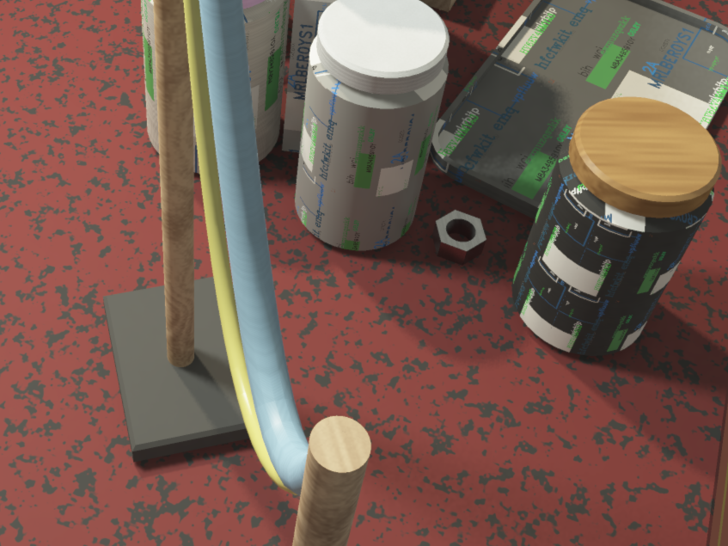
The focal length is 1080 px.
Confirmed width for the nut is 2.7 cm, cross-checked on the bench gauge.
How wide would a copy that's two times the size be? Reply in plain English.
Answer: That would be 5.4 cm.
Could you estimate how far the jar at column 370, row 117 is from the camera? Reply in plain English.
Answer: Depth: 50 cm.
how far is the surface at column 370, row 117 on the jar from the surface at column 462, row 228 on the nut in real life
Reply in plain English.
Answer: 12 cm
